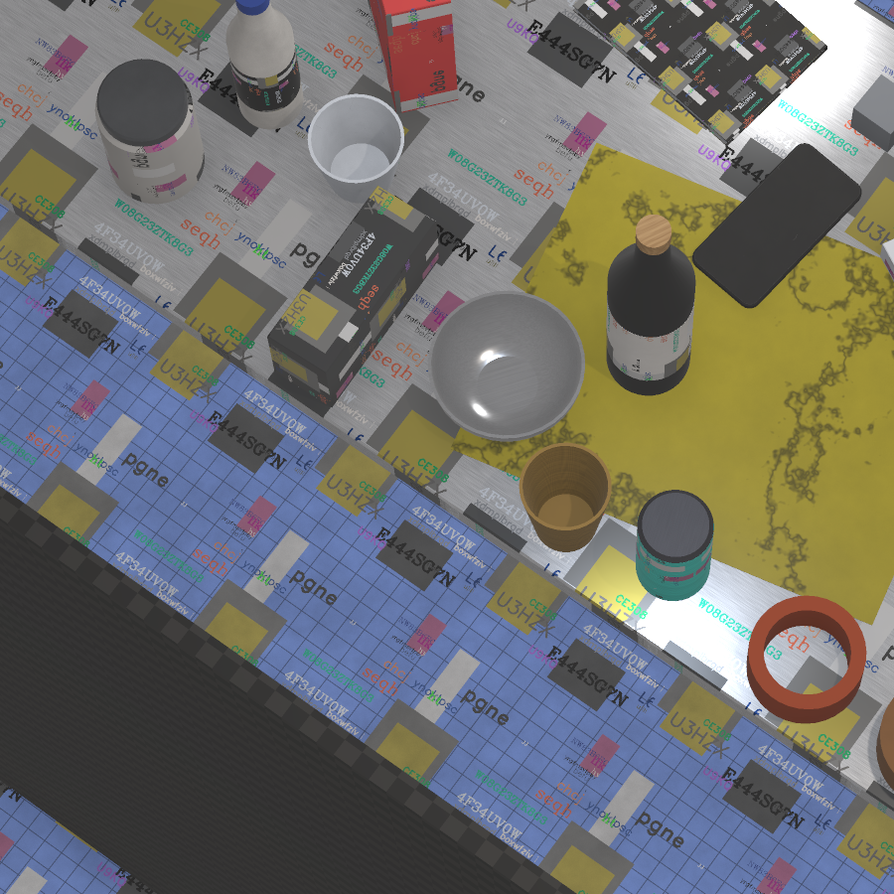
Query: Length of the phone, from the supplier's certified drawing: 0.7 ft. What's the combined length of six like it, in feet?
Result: 4.2 ft
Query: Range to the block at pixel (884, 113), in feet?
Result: 16.1 ft
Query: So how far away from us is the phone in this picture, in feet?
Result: 16.1 ft
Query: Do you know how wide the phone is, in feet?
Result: 0.3 ft
